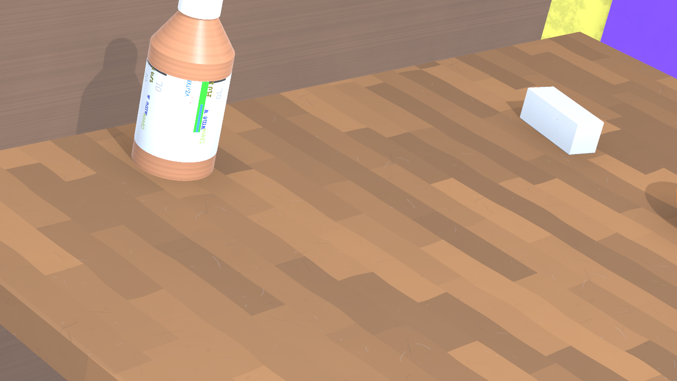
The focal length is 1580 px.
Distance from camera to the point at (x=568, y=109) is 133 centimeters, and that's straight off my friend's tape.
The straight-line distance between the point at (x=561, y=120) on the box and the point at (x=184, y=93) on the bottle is 36.8 centimeters.
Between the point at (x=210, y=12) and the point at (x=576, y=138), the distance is 37 centimeters.
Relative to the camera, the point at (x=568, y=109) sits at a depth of 133 centimeters.
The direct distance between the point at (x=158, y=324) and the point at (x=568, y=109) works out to 50.3 centimeters.
